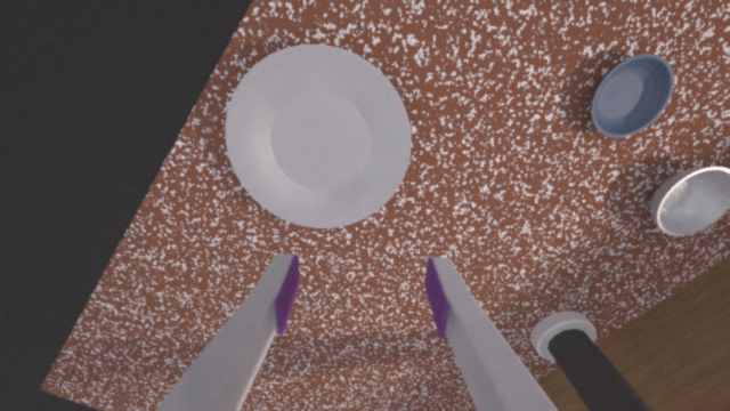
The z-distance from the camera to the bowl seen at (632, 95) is 310 mm.
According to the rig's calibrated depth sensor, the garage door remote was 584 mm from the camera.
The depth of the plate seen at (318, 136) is 317 mm.
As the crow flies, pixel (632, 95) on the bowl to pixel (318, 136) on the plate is 334 mm.
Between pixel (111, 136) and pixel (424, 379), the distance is 1143 mm.
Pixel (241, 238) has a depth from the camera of 372 mm.
